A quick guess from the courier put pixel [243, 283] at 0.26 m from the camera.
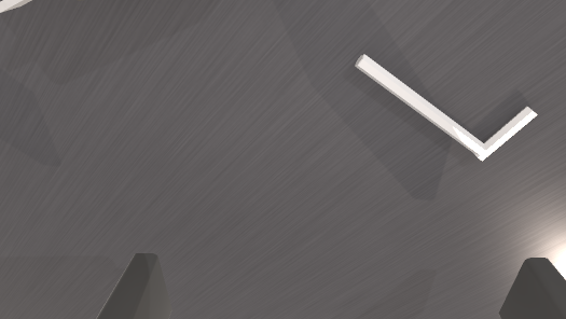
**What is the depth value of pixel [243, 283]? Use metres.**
Roughly 0.134 meters.

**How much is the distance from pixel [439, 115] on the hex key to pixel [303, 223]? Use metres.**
Roughly 0.051 meters.

